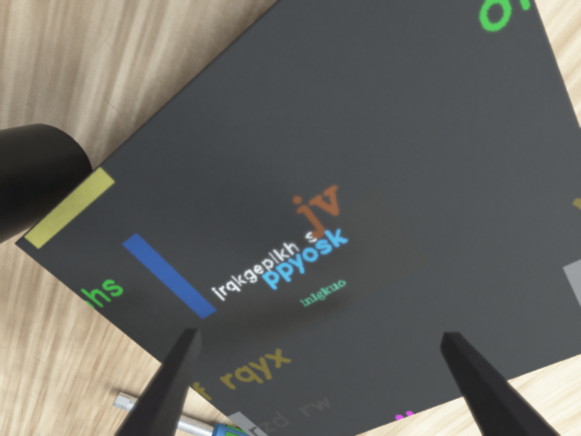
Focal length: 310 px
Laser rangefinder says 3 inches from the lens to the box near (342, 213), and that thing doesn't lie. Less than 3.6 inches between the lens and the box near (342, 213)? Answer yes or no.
Yes.
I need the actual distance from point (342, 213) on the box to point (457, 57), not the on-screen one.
~1.6 inches.
